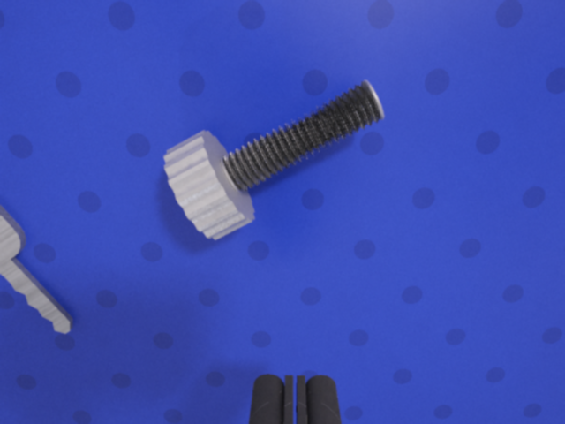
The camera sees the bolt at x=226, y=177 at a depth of 4.3 inches.
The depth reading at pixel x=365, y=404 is 6.3 inches.
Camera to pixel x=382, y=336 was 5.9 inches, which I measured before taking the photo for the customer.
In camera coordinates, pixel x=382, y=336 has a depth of 5.9 inches.
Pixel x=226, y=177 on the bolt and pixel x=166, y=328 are 2.8 inches apart.
